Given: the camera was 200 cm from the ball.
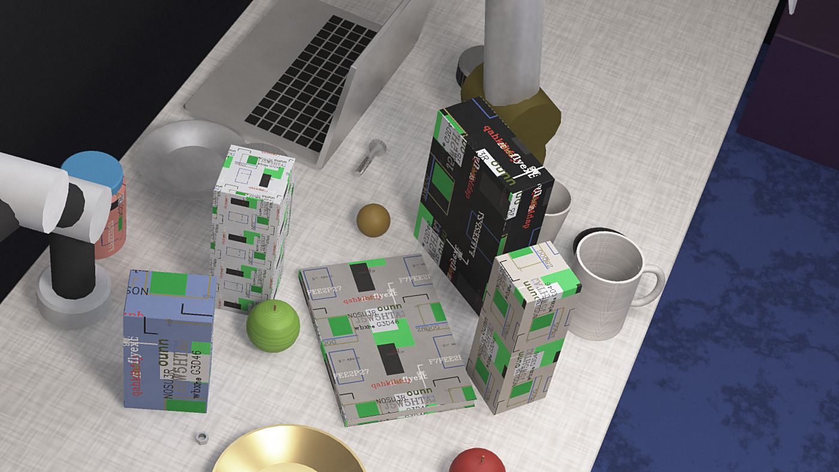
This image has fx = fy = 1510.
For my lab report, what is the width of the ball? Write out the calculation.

Distance ≈ 200.0 cm (as stated)
Edge pixels: (356, 220), (390, 220)
Size in the image = 390 − 356 = 34 px
Actual size = distance × size in the image / focal length = 200.0 × 34 / 1510 = 4.5 cm
